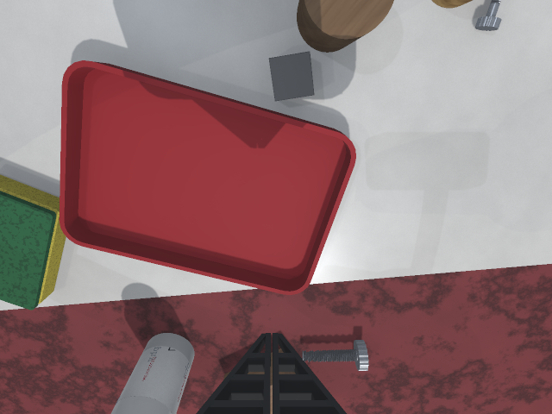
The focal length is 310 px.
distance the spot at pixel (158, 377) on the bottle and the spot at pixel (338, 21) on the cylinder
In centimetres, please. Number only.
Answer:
26
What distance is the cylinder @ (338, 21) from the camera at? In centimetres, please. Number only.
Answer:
13.4
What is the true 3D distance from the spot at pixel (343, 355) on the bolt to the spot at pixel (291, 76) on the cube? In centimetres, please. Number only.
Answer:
22.4
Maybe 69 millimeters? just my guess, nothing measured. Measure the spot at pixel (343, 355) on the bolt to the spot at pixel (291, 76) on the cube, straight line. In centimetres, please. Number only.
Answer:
22.4
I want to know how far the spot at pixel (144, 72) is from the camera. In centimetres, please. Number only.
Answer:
19.8
